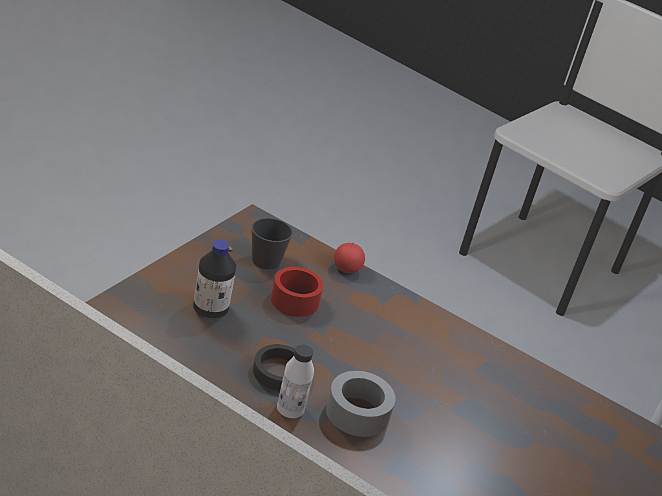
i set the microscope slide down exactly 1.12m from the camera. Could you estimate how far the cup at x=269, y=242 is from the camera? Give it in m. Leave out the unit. 2.05
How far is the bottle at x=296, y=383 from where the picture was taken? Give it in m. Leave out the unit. 1.73
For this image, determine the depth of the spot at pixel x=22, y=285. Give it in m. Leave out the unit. 1.58
